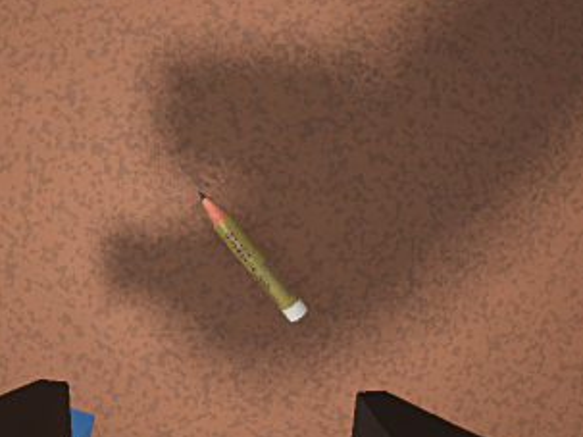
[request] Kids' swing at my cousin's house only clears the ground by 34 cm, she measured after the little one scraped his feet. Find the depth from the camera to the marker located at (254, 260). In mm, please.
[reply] 393 millimeters
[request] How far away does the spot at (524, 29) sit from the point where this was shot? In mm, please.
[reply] 414 millimeters
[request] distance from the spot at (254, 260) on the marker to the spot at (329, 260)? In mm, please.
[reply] 58 millimeters
